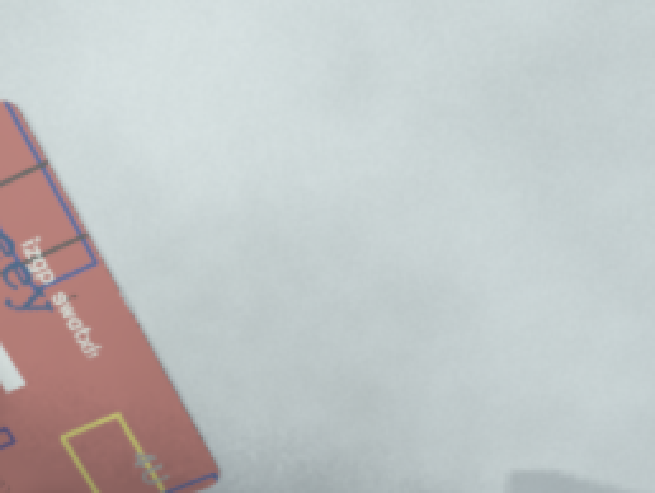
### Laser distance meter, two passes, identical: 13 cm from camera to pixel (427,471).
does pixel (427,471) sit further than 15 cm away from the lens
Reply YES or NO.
NO

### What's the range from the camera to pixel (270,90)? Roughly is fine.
11 cm

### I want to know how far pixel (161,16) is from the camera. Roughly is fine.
10 cm

